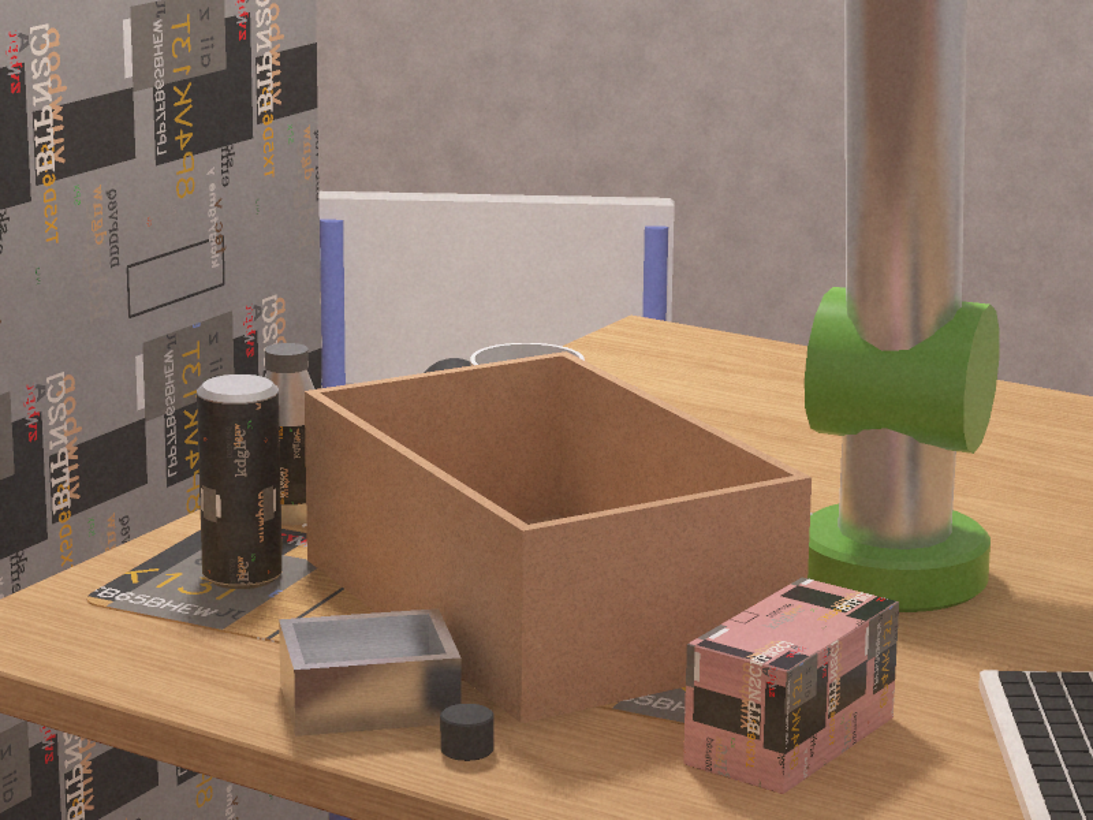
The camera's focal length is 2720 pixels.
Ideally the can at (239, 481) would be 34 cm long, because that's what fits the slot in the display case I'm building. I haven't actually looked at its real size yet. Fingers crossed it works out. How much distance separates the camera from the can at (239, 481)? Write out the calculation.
True size ≈ 14.0 cm
Opposite edges: (237, 374), (243, 587)
Size in pixels = √((243 - 237)² + (587 - 374)²) = 213 px
Distance from the camera = focal length × true size / size in pixels = 2720 × 14.0 / 213 = 178.8 cm
